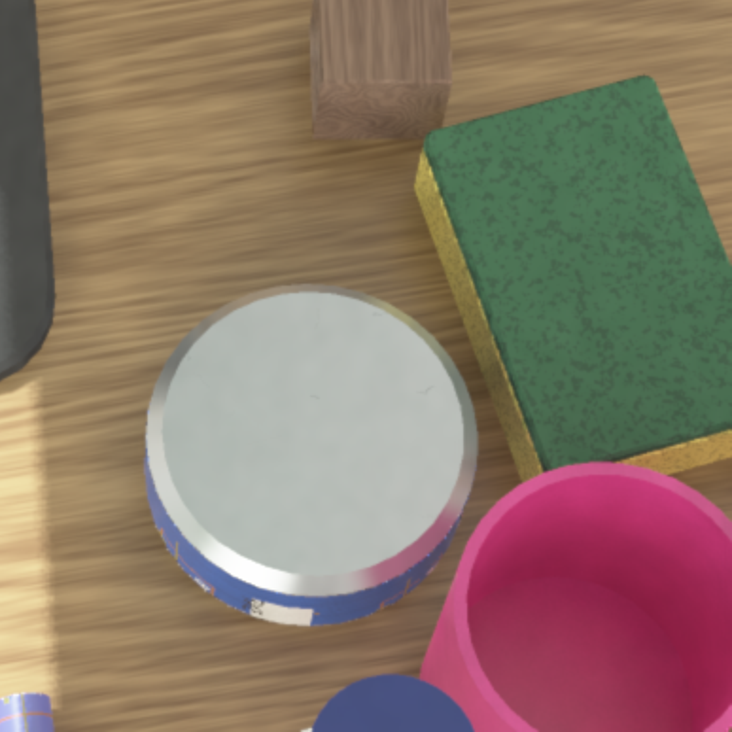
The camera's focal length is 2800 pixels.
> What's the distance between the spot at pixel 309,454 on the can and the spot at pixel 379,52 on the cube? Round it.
approximately 12 cm
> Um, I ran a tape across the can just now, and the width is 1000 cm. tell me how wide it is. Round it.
1000 cm can't be right. It looks like about 8 cm.
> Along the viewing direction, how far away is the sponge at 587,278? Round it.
approximately 73 cm
